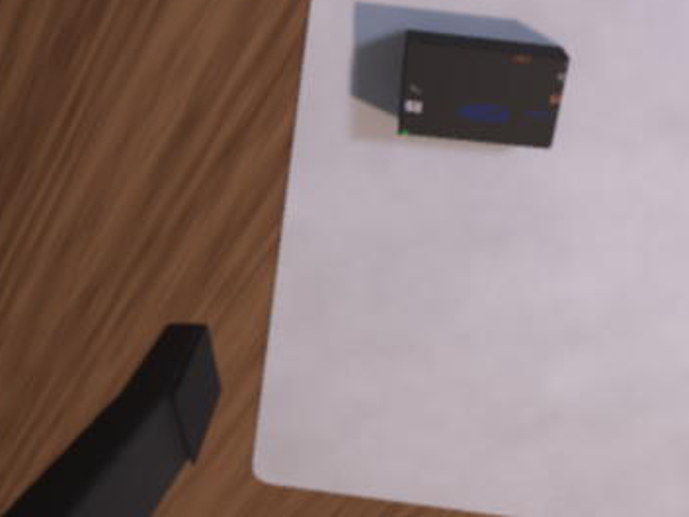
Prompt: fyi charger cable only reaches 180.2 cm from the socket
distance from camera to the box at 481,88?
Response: 29.1 cm.

